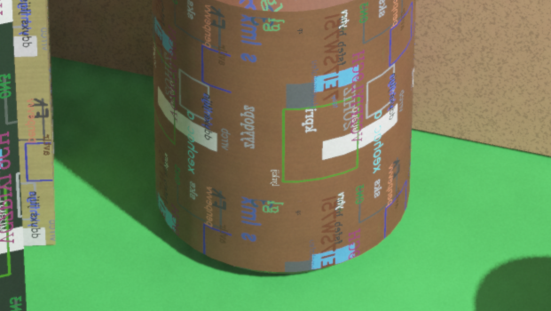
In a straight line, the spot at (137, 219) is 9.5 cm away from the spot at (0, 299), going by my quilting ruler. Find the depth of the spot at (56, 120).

105 cm.

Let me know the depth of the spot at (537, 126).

103.3 cm.

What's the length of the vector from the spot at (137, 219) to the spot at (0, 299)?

9.5 cm.

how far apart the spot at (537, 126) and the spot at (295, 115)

9.2 cm.

